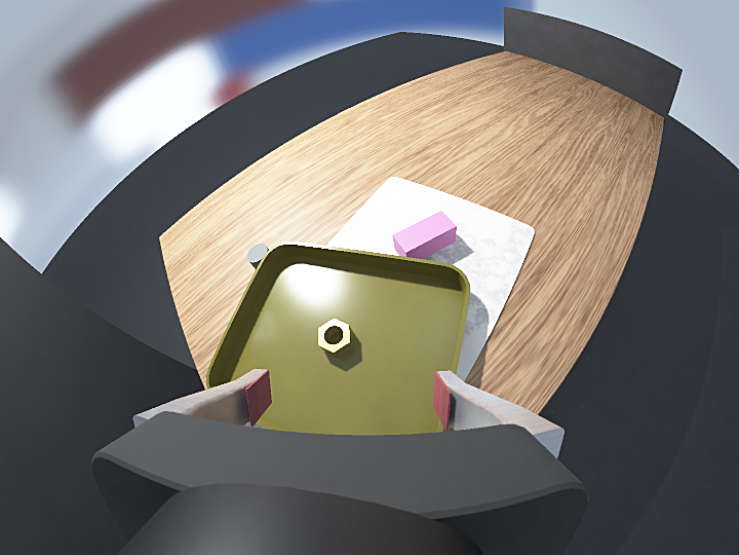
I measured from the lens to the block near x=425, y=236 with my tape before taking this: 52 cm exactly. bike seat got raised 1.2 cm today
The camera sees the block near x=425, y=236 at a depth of 52 cm.
